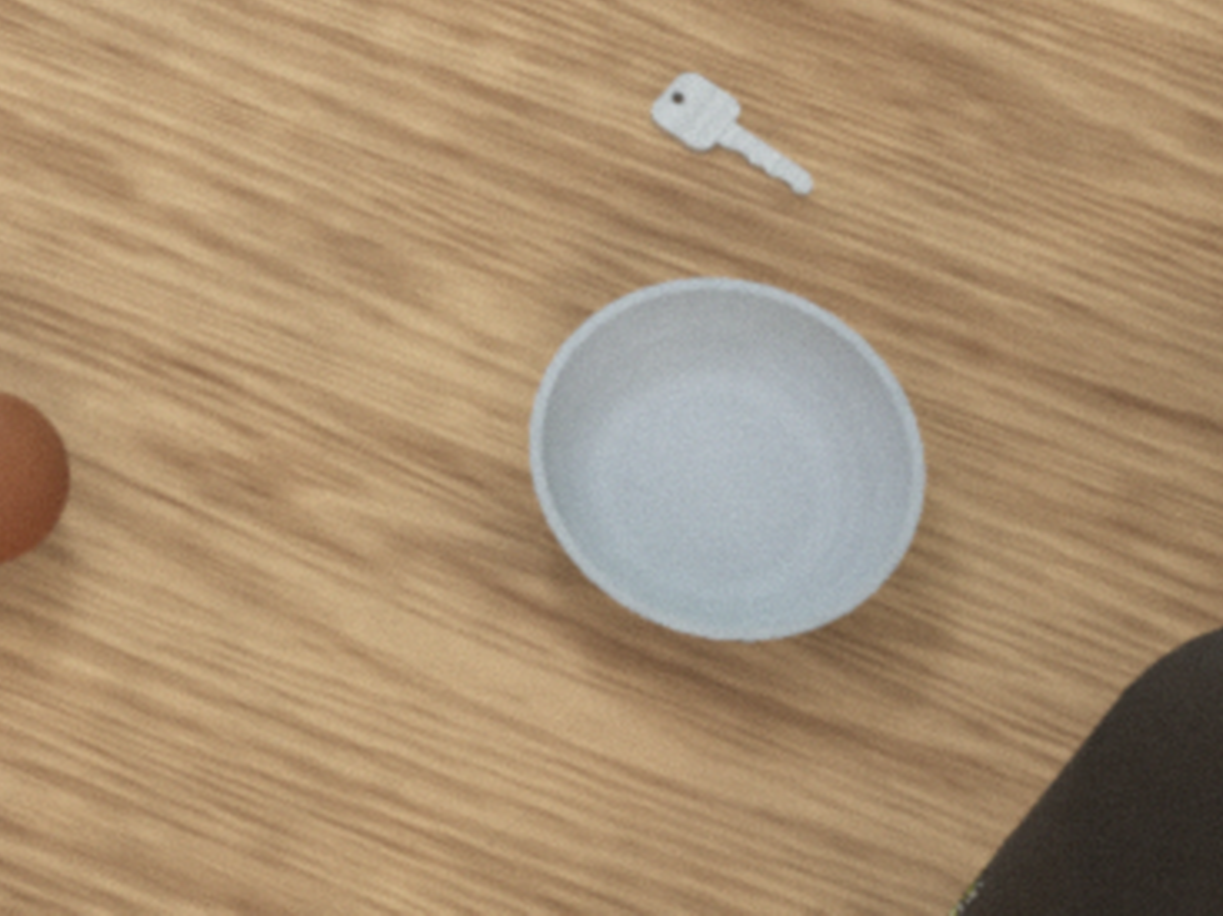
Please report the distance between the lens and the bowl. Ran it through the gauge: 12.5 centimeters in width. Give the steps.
Physical size = 12.5 cm (from the question)
Edge pixels: (531, 458), (921, 458)
Size in pixels = 921 − 531 = 390 px
Focal length ≈ 3000 px
Depth = focal length × physical size ÷ size in pixels = 3000 × 12.5 ÷ 390 = 96.2 cm
